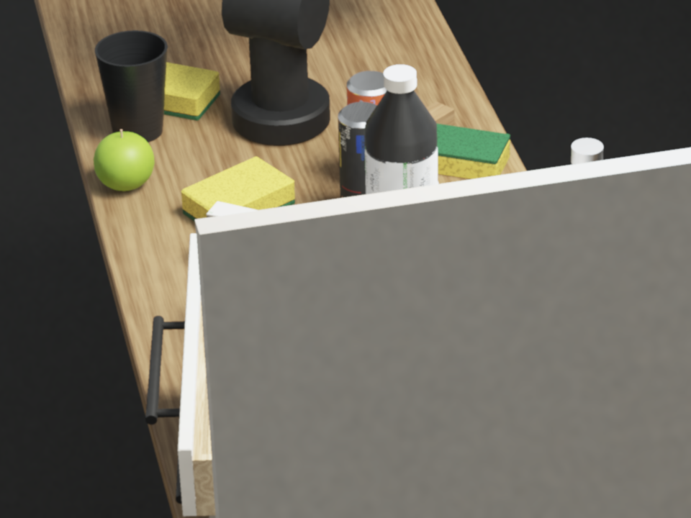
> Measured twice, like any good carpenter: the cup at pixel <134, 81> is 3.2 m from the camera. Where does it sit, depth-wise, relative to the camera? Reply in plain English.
Depth: 3.2 m.
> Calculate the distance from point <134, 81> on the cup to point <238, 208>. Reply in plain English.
0.29 m
